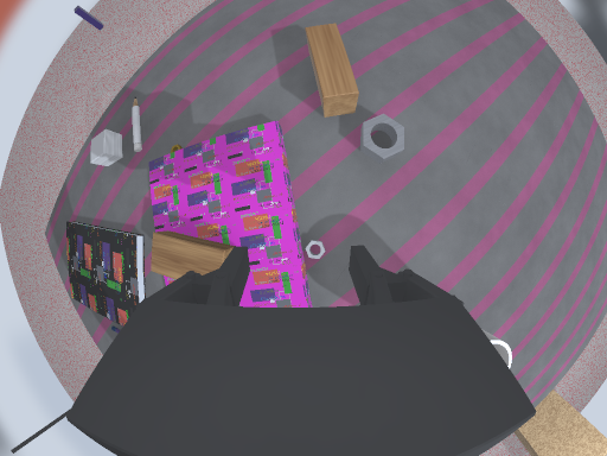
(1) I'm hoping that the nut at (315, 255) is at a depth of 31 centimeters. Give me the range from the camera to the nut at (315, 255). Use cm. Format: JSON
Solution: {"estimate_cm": 21.9}
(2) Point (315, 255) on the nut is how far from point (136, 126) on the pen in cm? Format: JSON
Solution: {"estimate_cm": 27.6}
